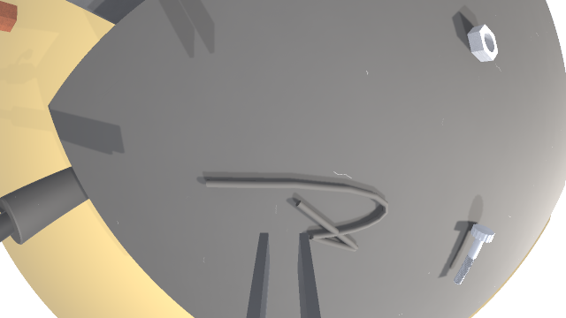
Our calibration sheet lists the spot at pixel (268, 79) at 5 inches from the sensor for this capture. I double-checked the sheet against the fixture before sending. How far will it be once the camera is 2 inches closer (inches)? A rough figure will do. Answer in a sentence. It works out to 3 inches.
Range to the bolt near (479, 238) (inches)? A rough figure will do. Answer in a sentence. The camera is 6 inches from the bolt near (479, 238).
